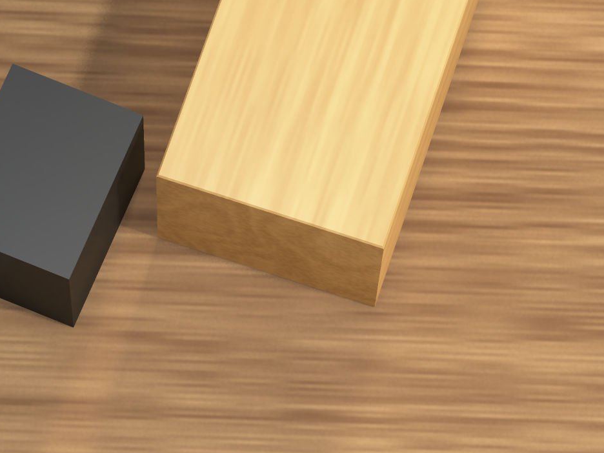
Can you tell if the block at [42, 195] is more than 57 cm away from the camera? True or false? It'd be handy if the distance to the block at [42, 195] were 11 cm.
true
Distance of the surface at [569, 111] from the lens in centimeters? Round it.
88 cm
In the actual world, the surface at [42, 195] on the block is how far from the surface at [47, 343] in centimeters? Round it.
4 cm
